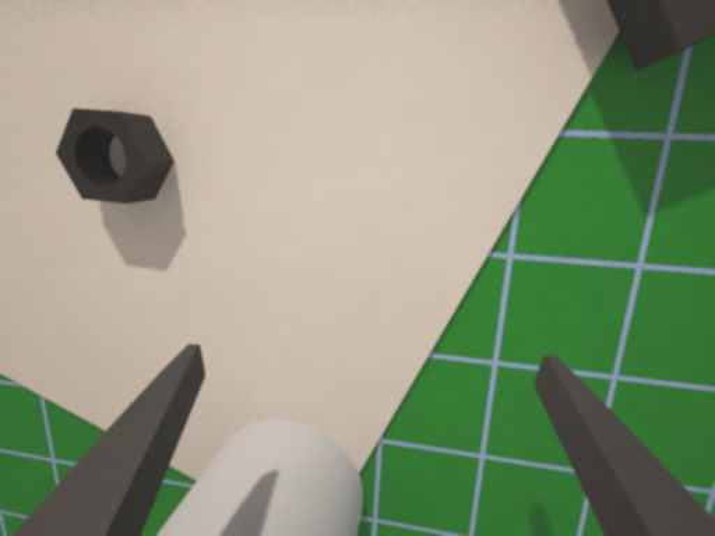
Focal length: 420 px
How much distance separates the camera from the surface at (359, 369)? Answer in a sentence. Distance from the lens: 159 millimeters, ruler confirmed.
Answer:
Measured from the camera, the surface at (359, 369) is 159 millimeters away.
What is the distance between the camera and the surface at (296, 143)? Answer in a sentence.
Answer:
Relative to the camera, the surface at (296, 143) sits at a depth of 142 millimeters.
